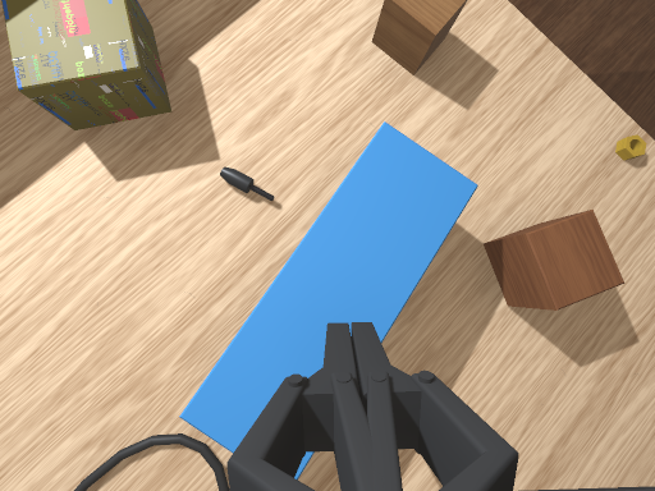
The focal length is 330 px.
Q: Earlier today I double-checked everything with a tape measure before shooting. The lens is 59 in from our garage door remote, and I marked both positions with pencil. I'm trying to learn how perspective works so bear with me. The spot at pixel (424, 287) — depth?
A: 9.2 in.
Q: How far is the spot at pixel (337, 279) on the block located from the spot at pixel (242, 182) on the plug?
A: 3.8 in.
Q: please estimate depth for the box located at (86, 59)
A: 7.2 in.
